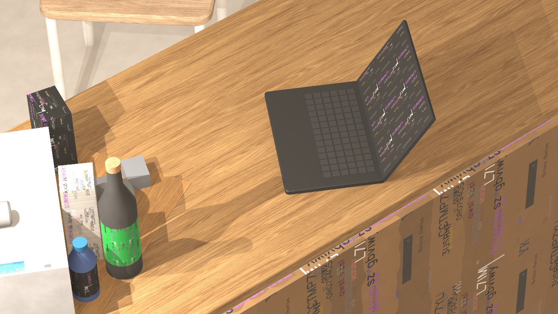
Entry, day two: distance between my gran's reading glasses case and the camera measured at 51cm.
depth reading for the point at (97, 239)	418cm
